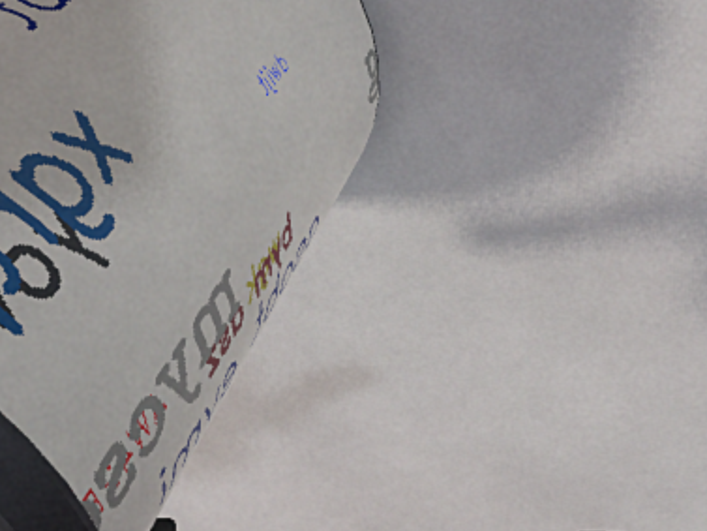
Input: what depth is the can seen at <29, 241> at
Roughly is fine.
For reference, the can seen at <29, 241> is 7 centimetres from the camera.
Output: The depth of the can seen at <29, 241> is 7 centimetres.
